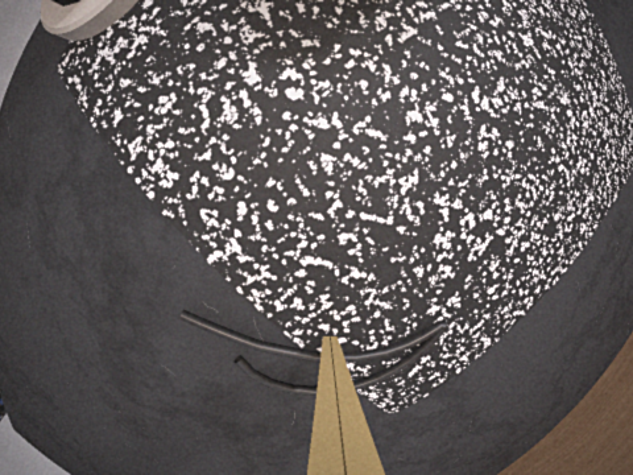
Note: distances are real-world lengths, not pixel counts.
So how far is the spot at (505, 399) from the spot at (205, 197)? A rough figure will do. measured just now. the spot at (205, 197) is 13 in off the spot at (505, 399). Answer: The 3D distance between the spot at (505, 399) and the spot at (205, 197) comes to 13 in.
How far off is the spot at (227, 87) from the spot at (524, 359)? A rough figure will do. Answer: In the real scene, the spot at (524, 359) and the spot at (227, 87) are separated by 12 in, point to point.
